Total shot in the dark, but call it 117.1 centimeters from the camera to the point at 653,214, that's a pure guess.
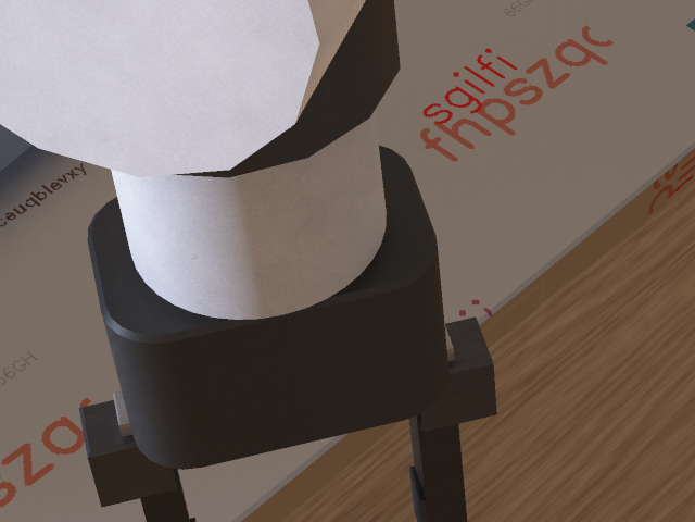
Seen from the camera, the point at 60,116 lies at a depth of 44.7 centimeters.
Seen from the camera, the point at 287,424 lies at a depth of 54.9 centimeters.
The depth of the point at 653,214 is 219.2 centimeters.
